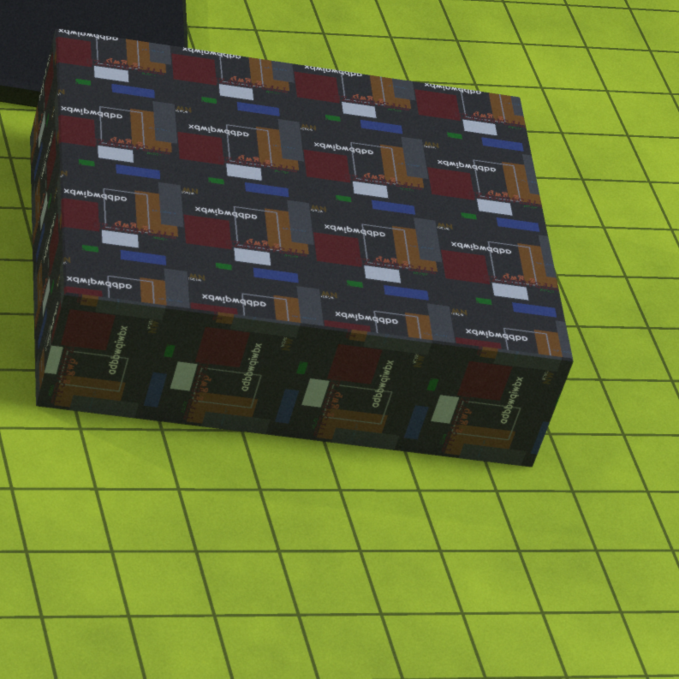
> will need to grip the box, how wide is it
0.21 m
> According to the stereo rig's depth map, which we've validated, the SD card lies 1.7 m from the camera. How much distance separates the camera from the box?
1.27 m
